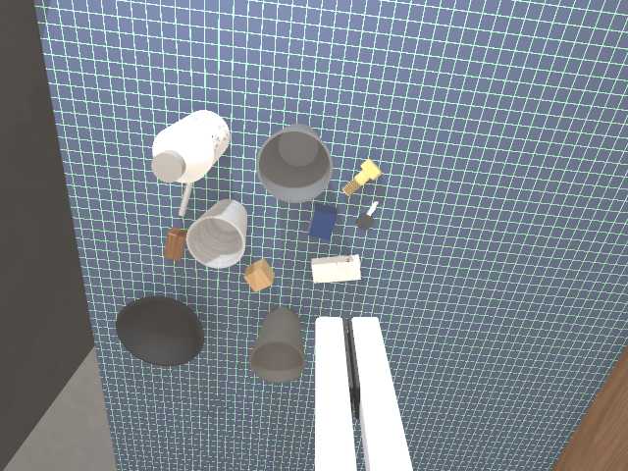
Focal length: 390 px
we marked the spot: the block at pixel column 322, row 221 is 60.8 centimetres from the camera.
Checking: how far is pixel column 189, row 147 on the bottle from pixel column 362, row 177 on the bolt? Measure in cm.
Around 25.5 centimetres
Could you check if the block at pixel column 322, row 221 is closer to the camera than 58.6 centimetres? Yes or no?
No
